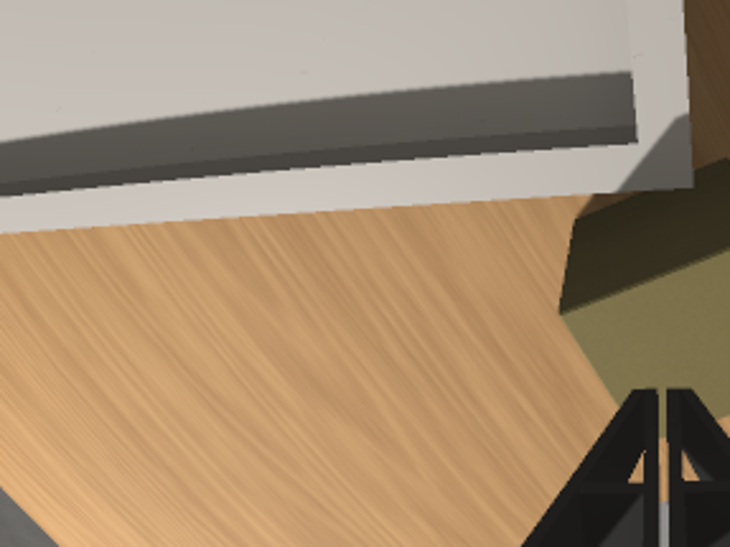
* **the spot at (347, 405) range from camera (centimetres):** 17.4
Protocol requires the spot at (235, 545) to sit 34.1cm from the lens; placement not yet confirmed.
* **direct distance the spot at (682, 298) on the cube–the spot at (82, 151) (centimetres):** 11.4
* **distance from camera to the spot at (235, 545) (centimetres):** 21.6
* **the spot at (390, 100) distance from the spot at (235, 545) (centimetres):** 13.8
